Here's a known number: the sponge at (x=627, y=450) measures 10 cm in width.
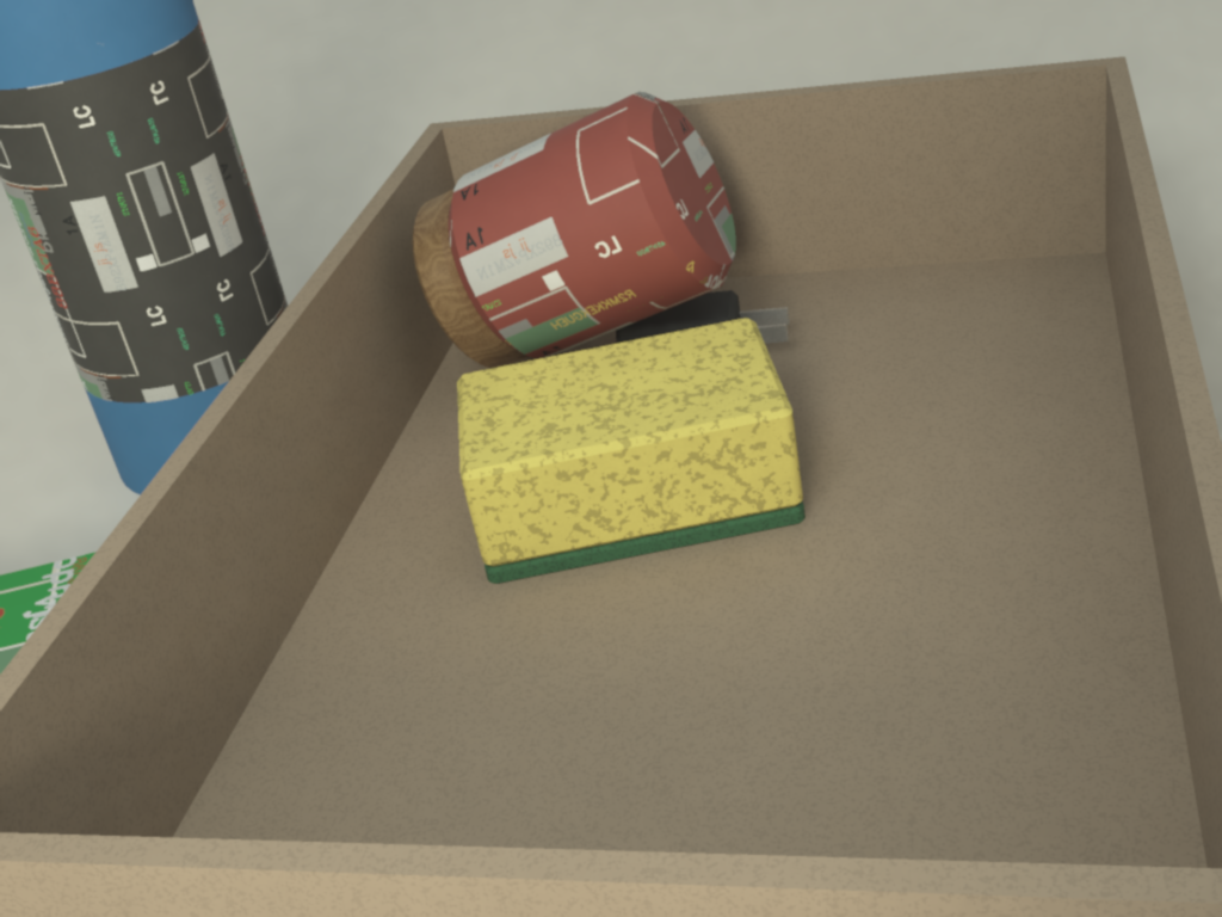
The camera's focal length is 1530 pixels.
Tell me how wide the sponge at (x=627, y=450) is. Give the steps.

Actual size = 10.0 cm (from the question)
So the width is 10.0 cm.
